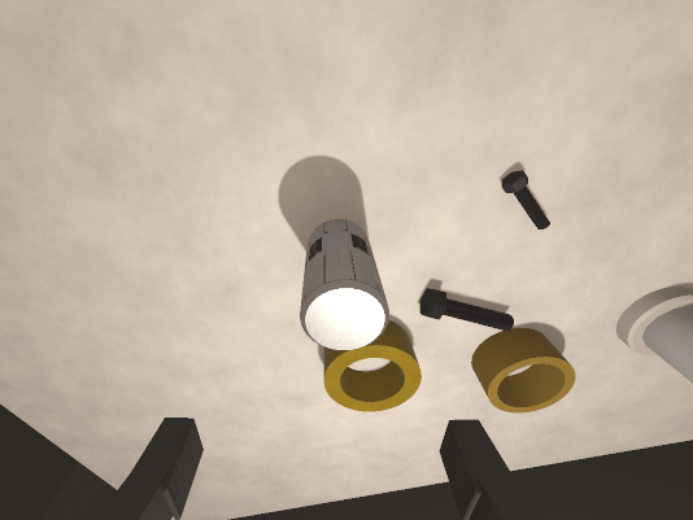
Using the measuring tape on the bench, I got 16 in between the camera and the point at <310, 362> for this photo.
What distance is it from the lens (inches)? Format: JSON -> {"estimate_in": 16}
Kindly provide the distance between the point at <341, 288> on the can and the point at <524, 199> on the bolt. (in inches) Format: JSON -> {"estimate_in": 8}
